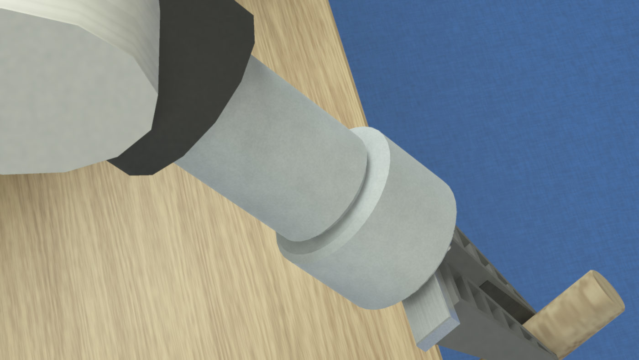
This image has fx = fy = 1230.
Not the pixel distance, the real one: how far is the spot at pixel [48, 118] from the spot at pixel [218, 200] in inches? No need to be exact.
About 12 inches.
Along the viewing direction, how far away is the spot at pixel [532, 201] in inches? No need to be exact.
About 58 inches.
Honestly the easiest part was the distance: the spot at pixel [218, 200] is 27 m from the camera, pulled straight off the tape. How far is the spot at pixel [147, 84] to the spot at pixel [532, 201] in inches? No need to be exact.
About 46 inches.
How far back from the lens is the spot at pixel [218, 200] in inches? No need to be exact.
It looks closer to 27 inches, so I'd double-check that 27 m.
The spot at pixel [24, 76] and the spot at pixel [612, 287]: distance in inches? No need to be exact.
About 11 inches.
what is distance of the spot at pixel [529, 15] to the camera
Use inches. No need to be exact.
About 64 inches.
